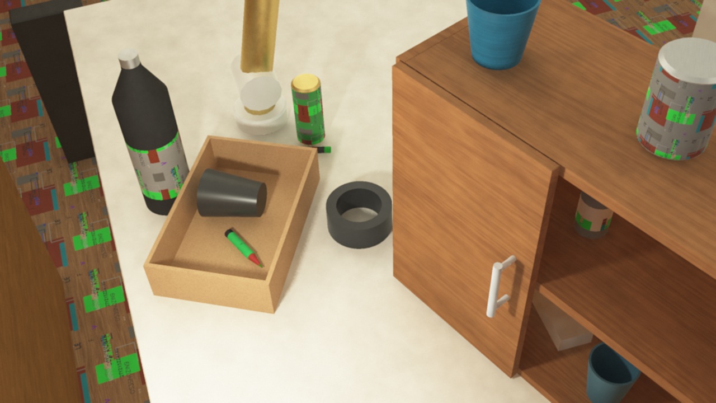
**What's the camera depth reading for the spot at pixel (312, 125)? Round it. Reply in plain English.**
Somewhere near 58 inches.

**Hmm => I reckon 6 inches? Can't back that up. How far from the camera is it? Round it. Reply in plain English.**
It's 58 inches away.

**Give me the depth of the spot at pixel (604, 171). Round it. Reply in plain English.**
I'd say 33 inches.

